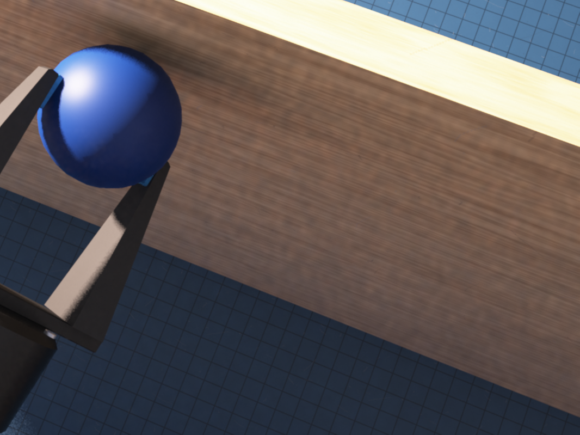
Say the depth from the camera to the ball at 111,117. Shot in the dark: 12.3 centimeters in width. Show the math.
True size ≈ 5.1 cm
Opposite edges: (52, 94), (177, 143)
Apparent size = √((177 − 52)² + (143 − 94)²) = 134 px
Focal length ≈ 800 px
Distance = focal length × true size / apparent size = 800 × 5.1 / 134 = 30.4 cm
